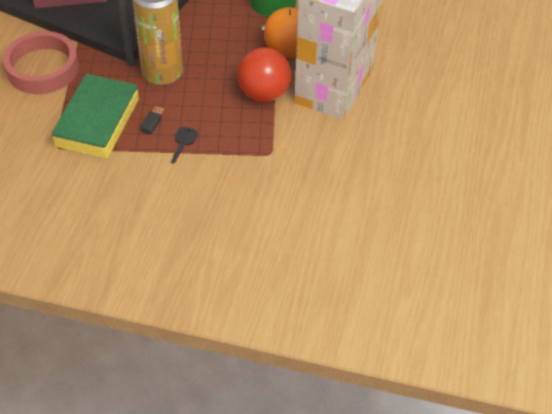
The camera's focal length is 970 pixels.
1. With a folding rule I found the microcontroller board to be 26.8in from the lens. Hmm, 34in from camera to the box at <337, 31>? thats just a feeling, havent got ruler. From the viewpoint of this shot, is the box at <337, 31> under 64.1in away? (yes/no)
yes
